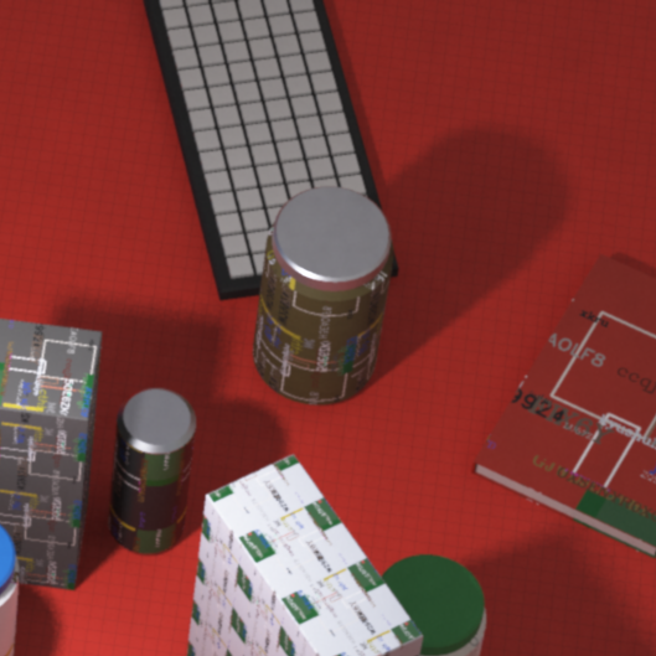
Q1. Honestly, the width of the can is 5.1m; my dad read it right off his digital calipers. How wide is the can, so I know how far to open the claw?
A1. About 0.05m, going by the photo. Is 5.1m a typo?

